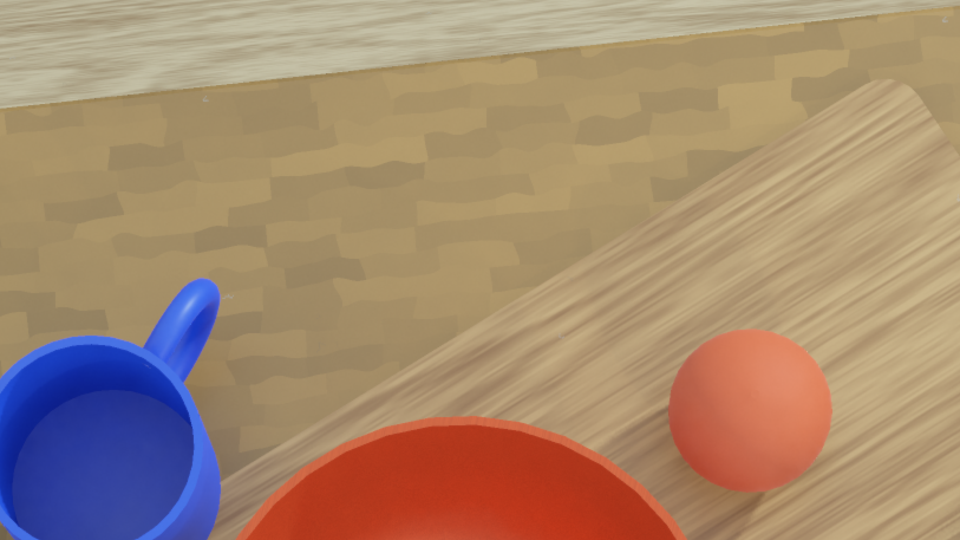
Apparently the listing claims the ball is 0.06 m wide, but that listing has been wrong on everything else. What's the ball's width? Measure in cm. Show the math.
Distance ≈ 130.5 cm
Endpoints: (674, 380), (824, 440)
Size in pixels = √((824 - 674)² + (440 - 380)²) = 162 px
Focal length ≈ 3800 px
Actual size = distance × size in pixels / focal length = 130.5 × 162 / 3800 = 5.6 cm
